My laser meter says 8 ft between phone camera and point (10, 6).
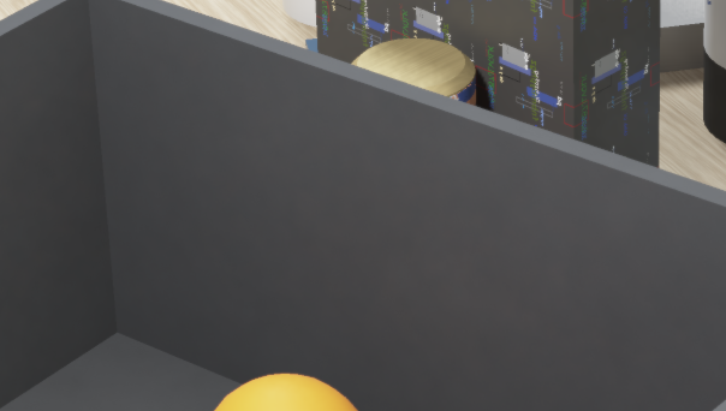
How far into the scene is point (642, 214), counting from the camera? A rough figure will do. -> 6 ft
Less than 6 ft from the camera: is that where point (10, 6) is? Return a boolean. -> False
